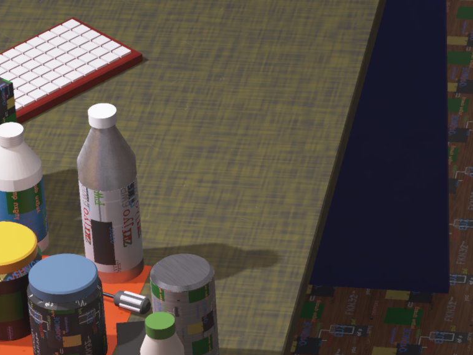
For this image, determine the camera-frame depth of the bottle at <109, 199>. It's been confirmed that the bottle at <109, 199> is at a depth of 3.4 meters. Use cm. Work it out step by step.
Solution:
Distance ≈ 340.0 cm (your figure)
No estimate is needed, so the answer is 340.0 cm.
